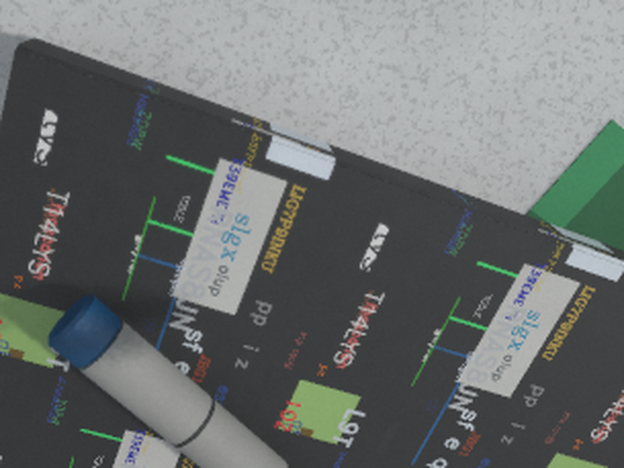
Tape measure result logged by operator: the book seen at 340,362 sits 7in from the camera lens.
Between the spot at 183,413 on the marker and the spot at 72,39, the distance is 4in.
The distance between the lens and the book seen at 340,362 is 7in.
